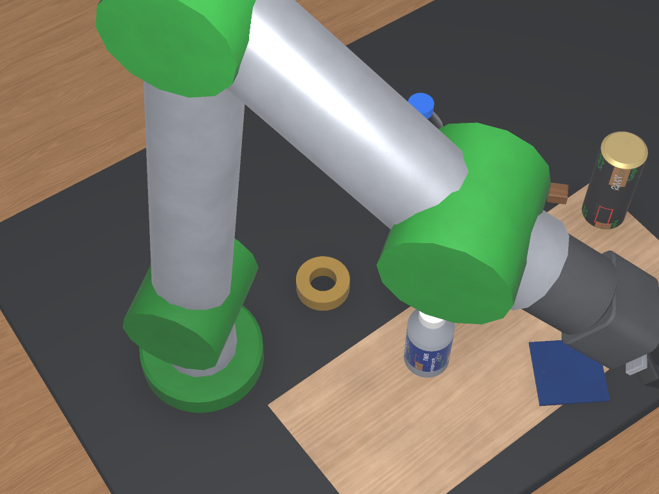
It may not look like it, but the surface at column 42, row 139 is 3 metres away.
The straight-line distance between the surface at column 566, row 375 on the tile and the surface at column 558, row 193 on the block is 0.27 metres.
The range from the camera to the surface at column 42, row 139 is 3 metres.
